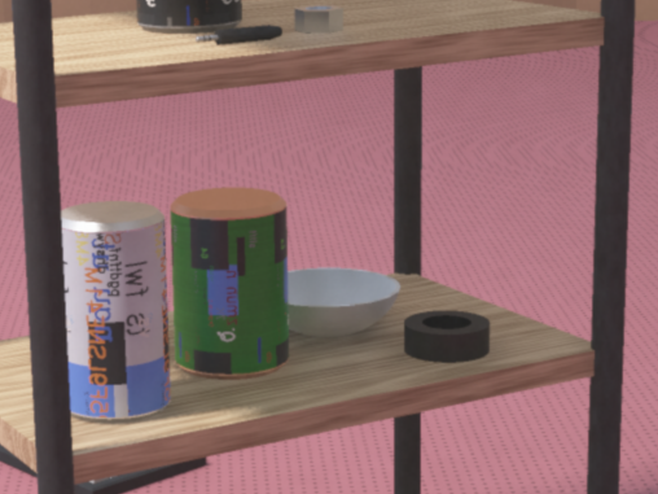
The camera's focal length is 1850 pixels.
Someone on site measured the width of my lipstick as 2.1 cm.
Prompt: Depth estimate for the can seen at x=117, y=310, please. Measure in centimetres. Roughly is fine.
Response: approximately 107 cm

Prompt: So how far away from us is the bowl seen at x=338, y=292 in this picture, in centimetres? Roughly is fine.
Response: approximately 131 cm

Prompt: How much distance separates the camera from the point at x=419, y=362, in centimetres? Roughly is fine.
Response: approximately 120 cm

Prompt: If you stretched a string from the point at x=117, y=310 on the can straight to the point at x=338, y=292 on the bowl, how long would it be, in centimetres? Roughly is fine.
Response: approximately 27 cm

